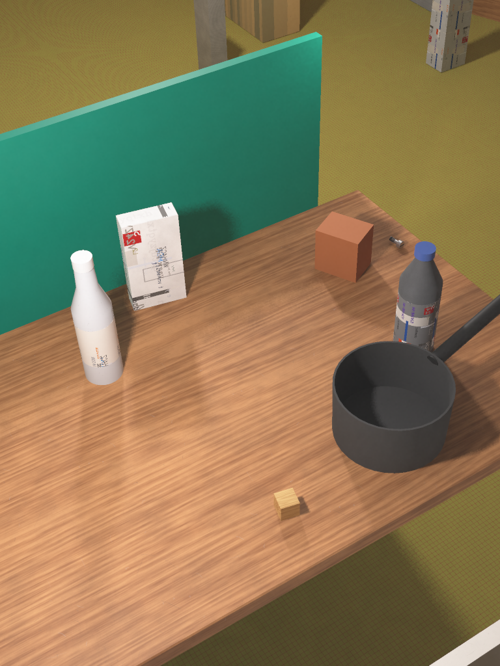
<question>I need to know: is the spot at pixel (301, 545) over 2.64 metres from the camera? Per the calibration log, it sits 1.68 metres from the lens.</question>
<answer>No</answer>
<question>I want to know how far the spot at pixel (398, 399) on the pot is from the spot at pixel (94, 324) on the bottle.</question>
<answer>Around 0.64 metres</answer>
